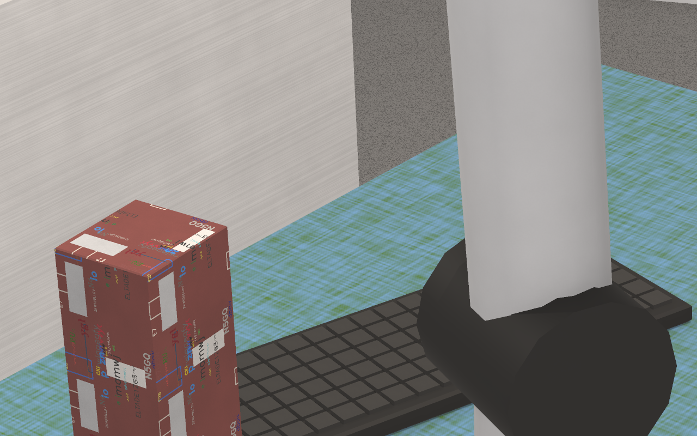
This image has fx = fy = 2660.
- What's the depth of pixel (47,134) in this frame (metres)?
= 2.13
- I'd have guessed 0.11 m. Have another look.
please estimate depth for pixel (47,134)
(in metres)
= 2.13
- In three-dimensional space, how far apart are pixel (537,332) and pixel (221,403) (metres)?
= 0.23
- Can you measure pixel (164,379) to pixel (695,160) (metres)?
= 0.64
